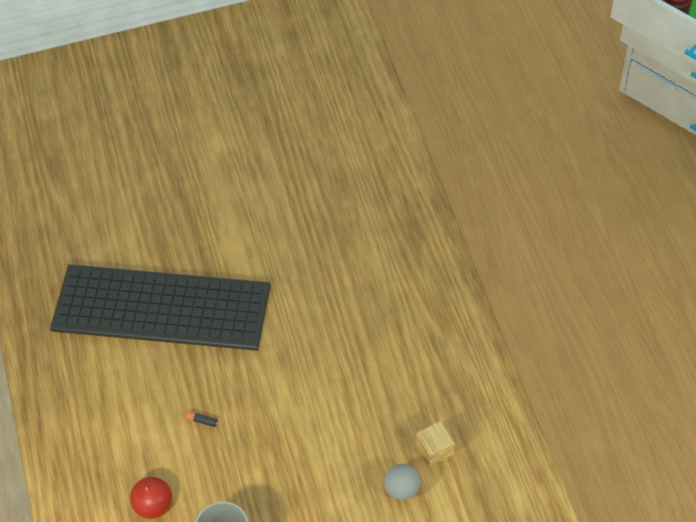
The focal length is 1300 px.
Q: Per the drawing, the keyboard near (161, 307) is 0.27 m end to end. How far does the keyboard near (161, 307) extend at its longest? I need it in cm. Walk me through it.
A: True span = 27.0 cm (as stated)
So the length is 27.0 cm.
